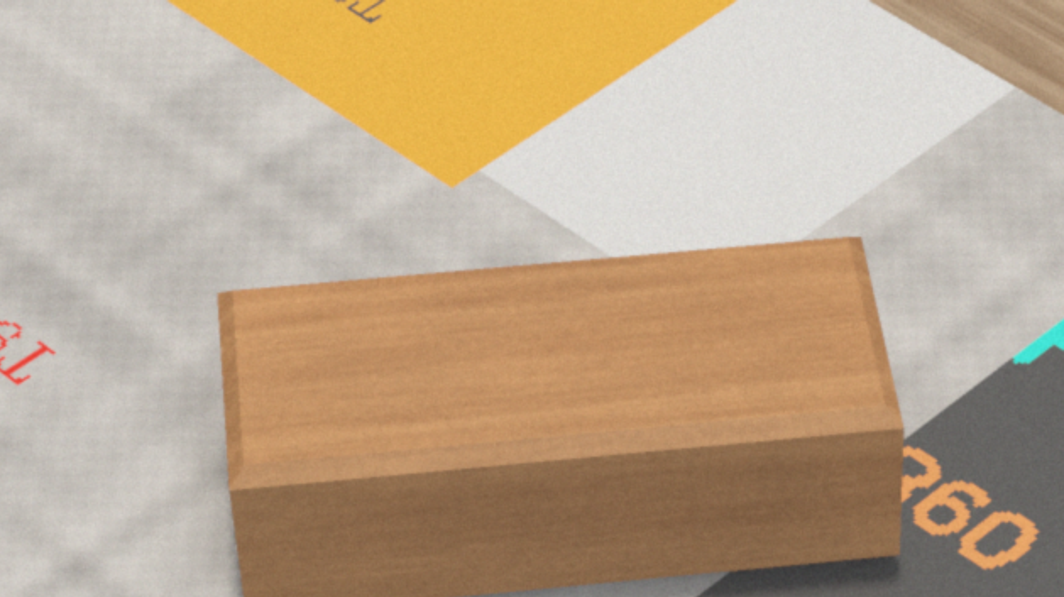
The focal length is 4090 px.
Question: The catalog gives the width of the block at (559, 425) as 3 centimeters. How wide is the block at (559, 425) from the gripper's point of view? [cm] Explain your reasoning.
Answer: True size = 3.0 cm (as stated)
There's nothing to calculate: the width is 3.0 cm.
